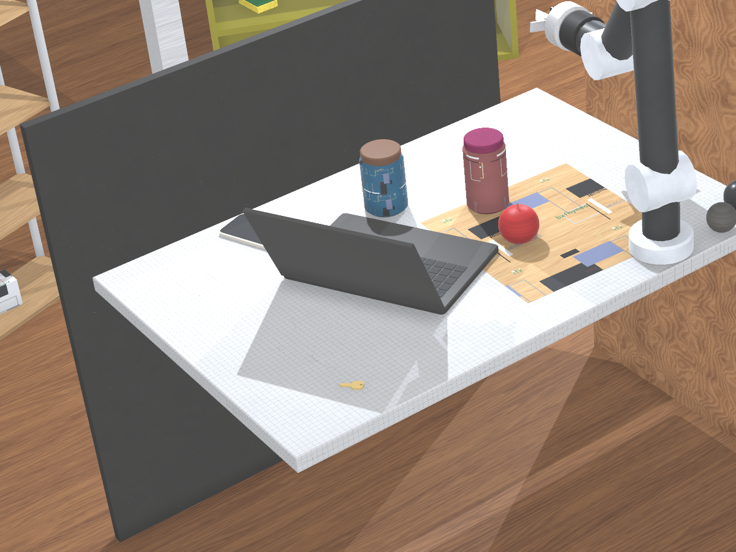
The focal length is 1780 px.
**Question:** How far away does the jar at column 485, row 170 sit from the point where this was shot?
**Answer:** 9.8 feet

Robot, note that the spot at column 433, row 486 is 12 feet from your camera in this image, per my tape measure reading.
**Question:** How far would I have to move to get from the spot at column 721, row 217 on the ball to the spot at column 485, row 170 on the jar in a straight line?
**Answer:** 1.4 feet

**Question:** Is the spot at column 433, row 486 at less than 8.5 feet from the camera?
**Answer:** no

